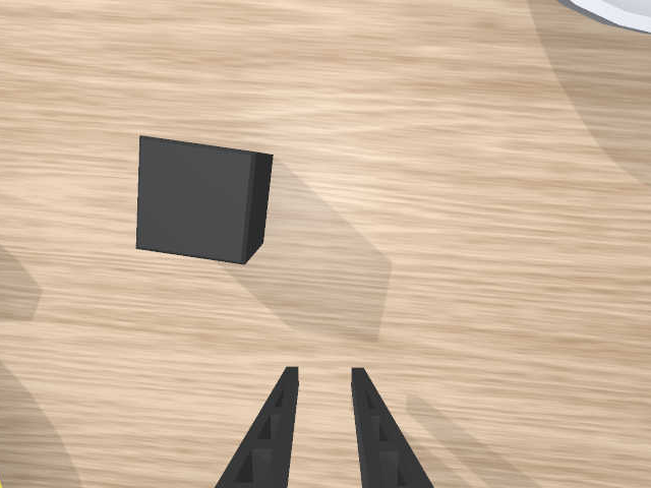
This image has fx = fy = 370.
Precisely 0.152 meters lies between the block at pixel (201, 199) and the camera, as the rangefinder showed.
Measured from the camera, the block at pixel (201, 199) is 0.152 meters away.
